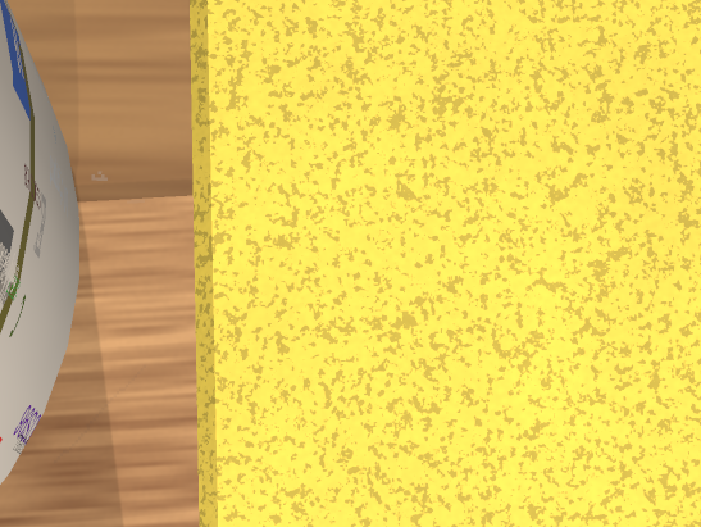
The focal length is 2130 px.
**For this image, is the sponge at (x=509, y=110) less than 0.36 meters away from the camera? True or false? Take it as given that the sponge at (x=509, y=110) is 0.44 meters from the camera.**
False

